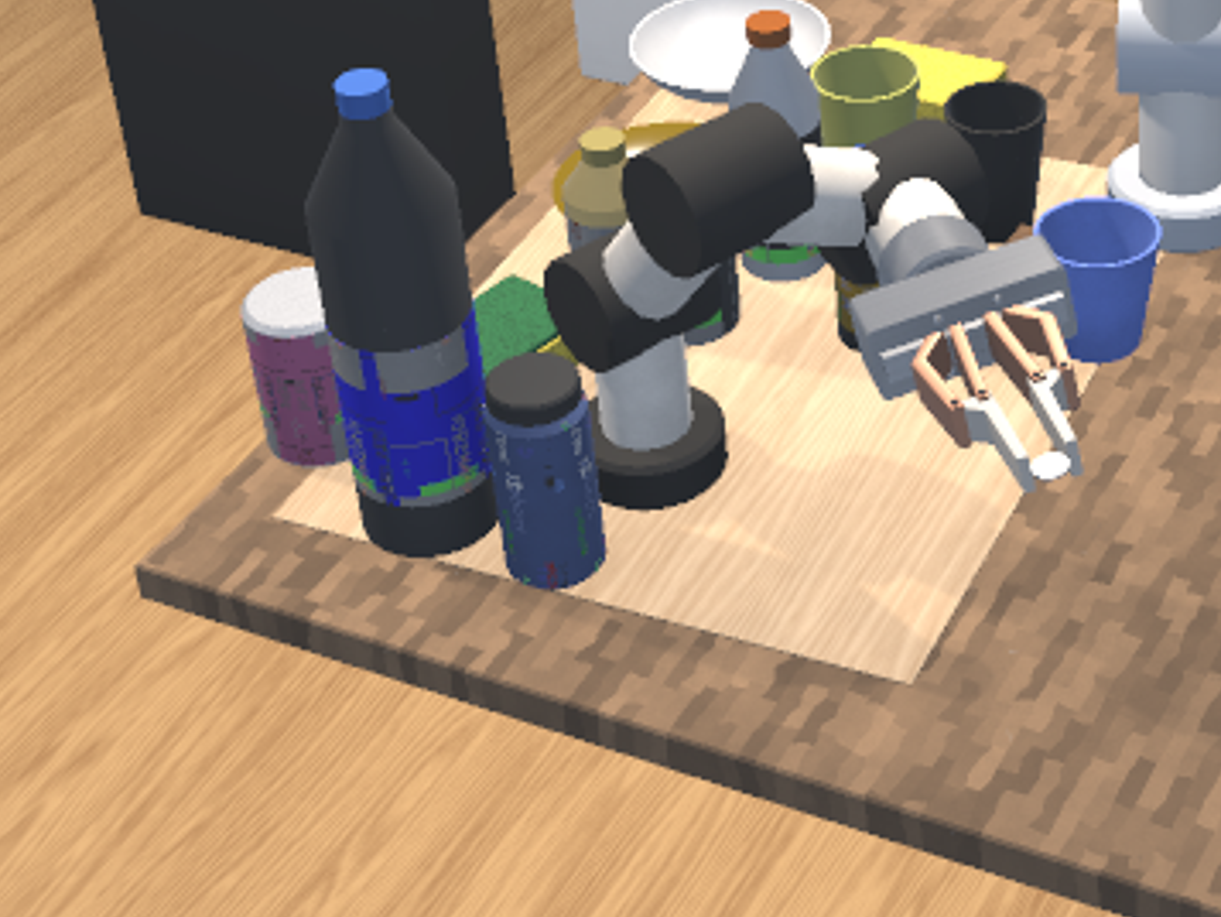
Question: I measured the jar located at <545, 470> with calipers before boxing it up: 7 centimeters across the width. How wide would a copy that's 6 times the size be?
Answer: It works out to 42 centimeters.

